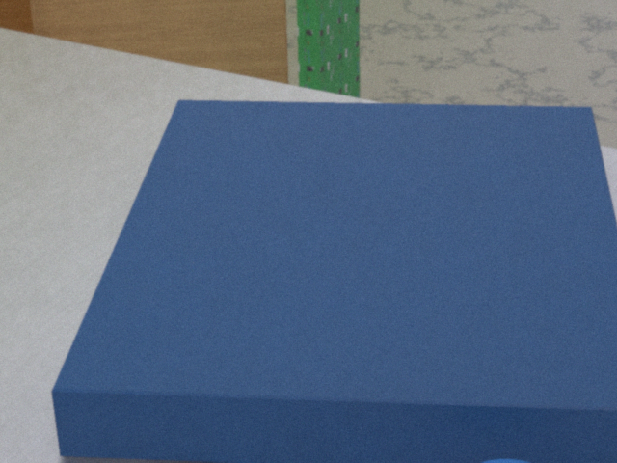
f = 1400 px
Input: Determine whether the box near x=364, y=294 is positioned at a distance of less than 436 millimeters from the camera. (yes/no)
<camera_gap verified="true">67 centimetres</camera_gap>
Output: no
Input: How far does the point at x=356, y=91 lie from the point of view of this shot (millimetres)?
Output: It's 2628 millimeters away.
